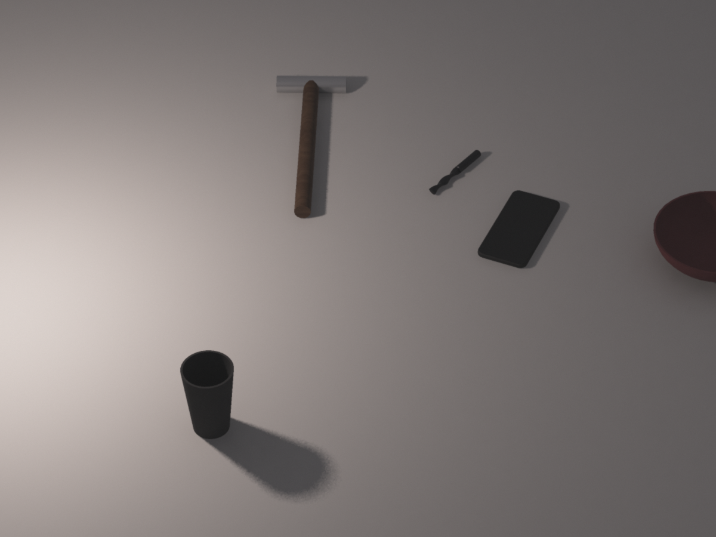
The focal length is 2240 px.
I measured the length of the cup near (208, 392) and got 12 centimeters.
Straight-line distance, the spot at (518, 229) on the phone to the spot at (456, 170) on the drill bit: 16 centimeters.
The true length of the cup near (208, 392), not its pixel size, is 12 centimeters.
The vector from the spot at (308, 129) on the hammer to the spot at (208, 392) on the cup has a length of 65 centimeters.
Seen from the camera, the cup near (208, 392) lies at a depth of 294 centimeters.
